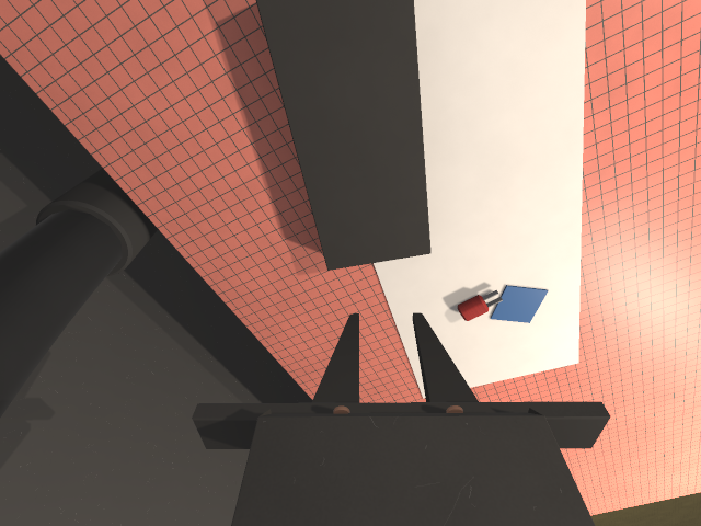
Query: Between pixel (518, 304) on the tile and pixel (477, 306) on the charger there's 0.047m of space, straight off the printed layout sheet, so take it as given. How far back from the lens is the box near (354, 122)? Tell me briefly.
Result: That's 0.239m.
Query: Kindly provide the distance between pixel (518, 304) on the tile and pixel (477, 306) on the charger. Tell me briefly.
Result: Using the given value, 0.047m.
